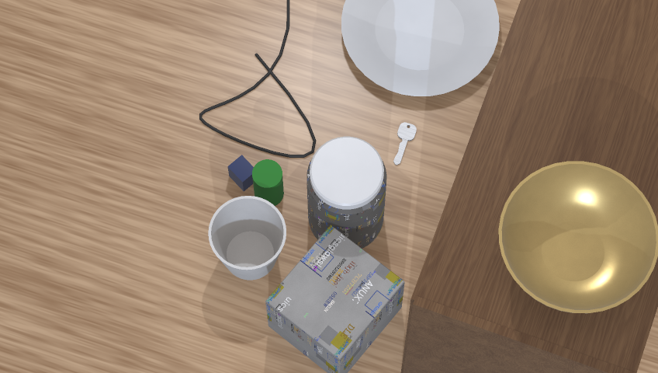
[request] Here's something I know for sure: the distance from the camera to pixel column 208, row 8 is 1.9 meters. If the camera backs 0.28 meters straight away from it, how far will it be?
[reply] 2.18 meters
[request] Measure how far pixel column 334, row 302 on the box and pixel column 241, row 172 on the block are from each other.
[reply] 0.18 meters
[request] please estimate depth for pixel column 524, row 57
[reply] 1.61 meters
